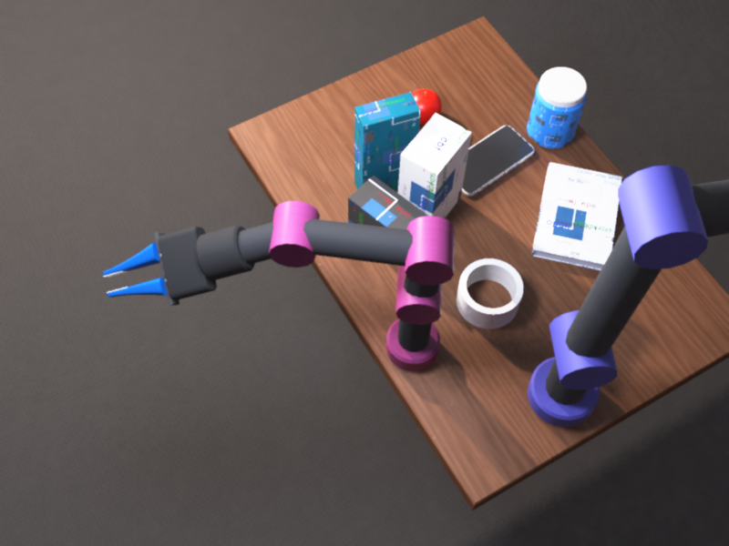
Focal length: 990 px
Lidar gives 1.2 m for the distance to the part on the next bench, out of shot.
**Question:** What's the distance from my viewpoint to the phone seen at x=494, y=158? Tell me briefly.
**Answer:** Relative to the camera, the phone seen at x=494, y=158 sits at a depth of 1.65 m.

